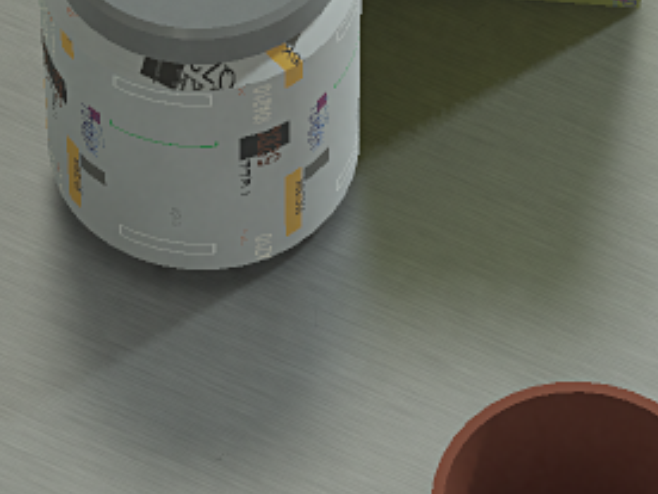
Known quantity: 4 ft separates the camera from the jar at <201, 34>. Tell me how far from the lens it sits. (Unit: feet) 4 ft.
